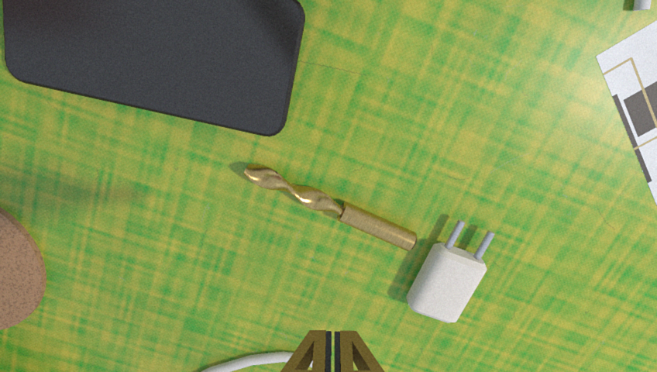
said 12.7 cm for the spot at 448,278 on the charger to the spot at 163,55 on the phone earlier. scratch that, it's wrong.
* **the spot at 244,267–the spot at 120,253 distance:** 7.7 cm
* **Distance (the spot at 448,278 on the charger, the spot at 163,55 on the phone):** 19.5 cm
